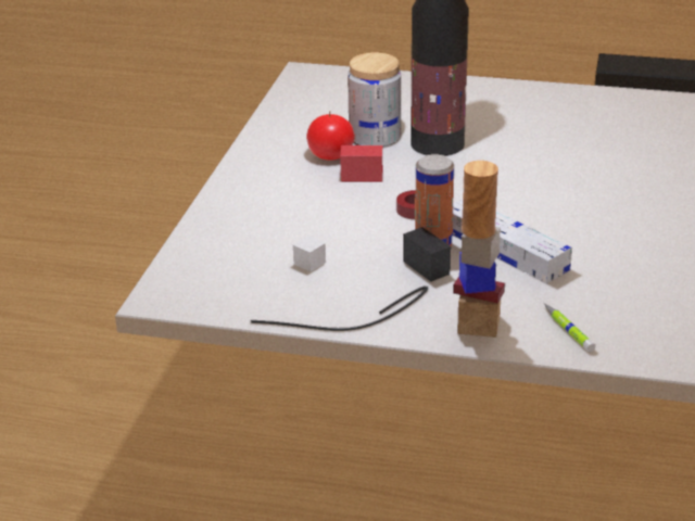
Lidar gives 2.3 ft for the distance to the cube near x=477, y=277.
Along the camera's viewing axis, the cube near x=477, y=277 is 2.3 ft out.
